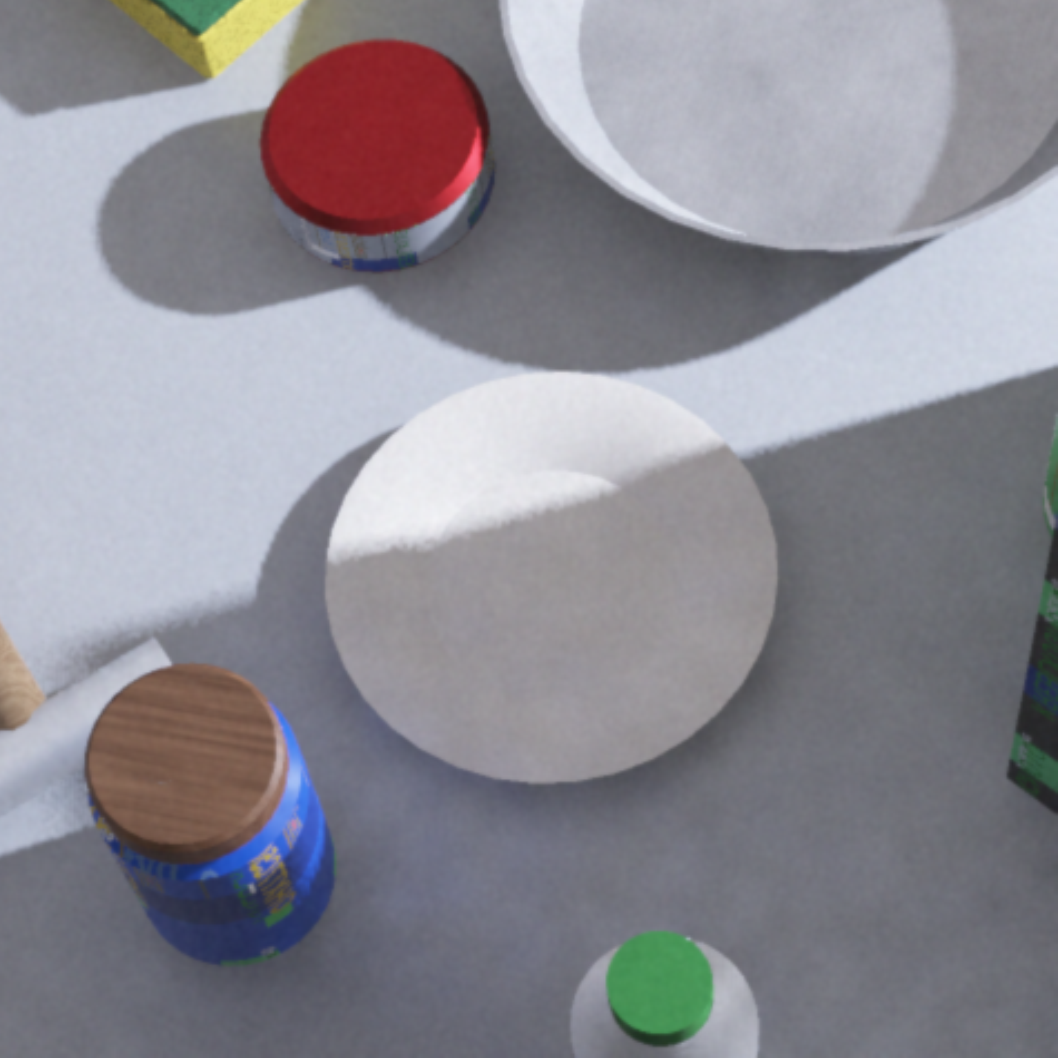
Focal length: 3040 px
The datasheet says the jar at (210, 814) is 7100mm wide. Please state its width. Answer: That 7100mm doesn't fit this picture. I'd estimate 65mm.
